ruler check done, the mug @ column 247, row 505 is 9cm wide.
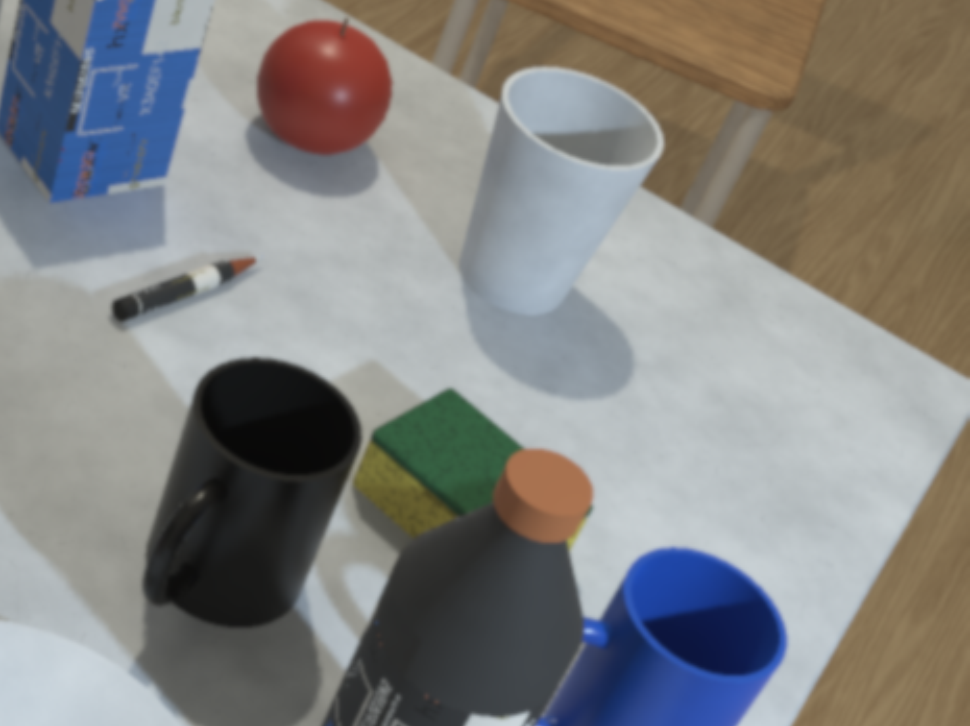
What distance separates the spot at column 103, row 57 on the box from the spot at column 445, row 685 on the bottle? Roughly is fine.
Straight line: 55cm.
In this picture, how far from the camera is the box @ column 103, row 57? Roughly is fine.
It's 120cm away.
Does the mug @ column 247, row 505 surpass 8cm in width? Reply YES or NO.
YES
